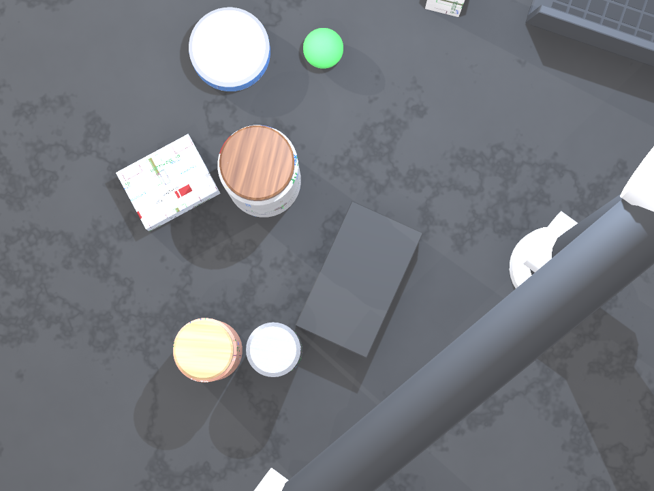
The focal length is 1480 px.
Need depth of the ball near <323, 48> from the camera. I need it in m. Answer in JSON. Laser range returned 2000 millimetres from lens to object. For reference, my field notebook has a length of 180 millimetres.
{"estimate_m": 2}
